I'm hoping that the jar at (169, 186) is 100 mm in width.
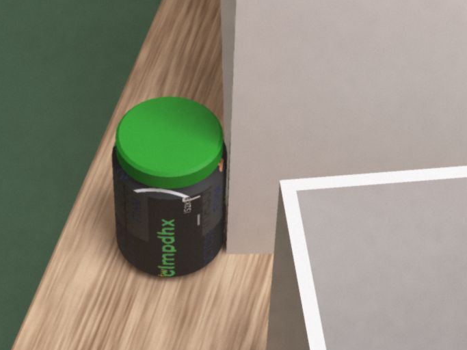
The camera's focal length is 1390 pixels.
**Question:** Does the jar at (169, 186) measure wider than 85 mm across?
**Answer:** No

